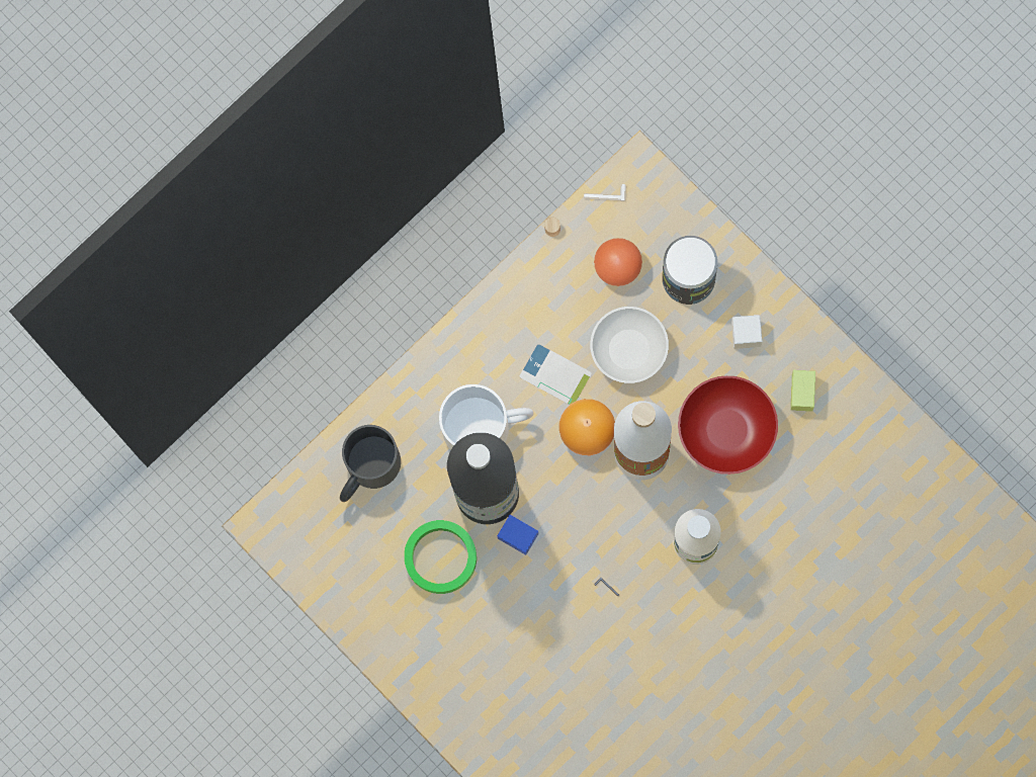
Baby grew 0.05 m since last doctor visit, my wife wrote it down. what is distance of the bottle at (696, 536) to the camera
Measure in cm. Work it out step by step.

Actual span ≈ 6.1 cm
Endpoints: (674, 536), (719, 536)
Span in the image = 719 - 674 = 45 px
Focal length ≈ 3210 px
Distance = focal length × actual span / span in the image = 3210 × 6.1 / 45 = 435.1 cm
